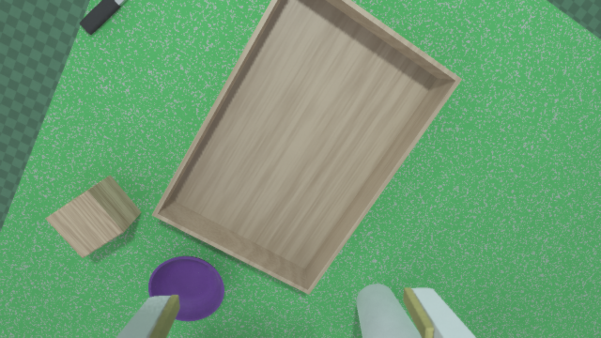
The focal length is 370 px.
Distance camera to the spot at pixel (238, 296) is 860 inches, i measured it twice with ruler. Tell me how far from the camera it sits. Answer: Roughly 17.8 inches. The 860 inches figure must have the wrong number or unit.
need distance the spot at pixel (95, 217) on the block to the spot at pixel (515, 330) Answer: 20.6 inches
